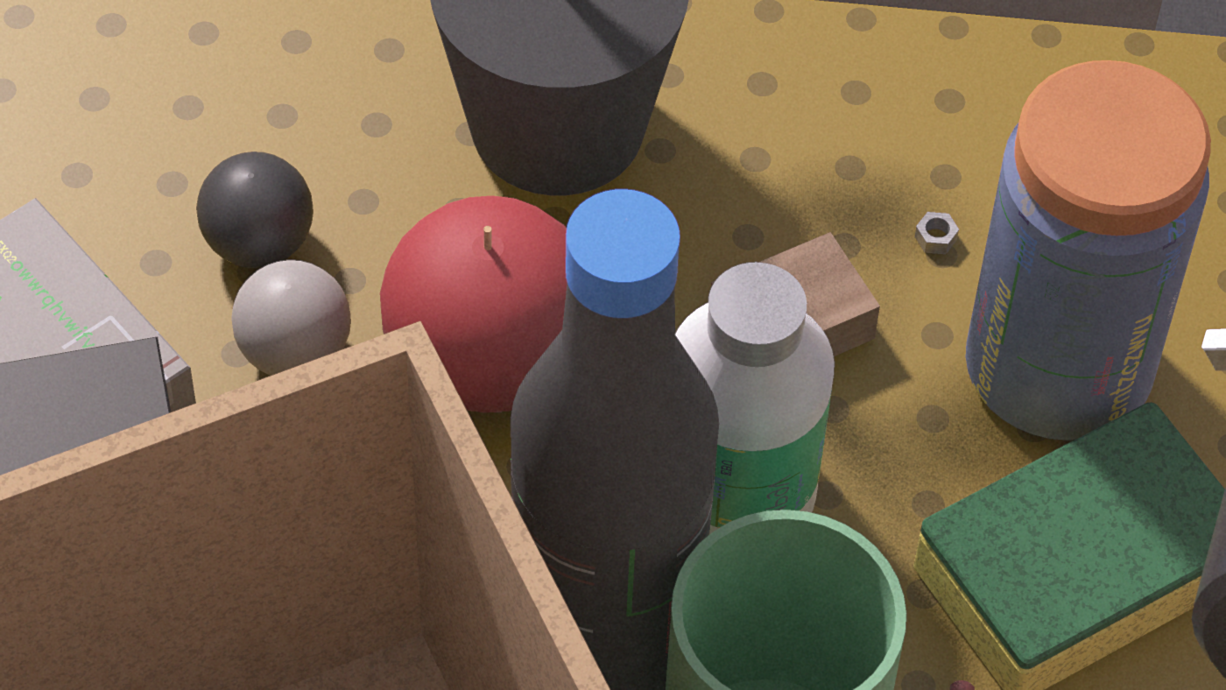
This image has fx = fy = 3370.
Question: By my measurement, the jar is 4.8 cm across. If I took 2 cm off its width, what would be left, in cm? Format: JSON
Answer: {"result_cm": 2.8}

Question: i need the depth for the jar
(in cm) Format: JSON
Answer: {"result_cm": 78.9}

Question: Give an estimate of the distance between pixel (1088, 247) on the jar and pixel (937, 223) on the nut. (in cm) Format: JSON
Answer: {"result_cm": 11.1}

